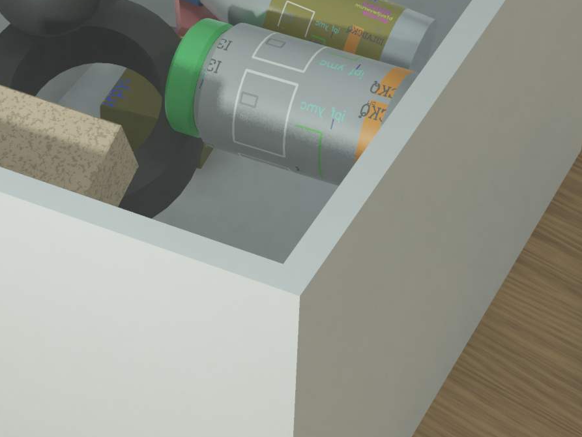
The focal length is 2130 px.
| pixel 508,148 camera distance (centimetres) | 105.4 |
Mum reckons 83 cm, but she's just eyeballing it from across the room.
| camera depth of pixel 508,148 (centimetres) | 105.4 |
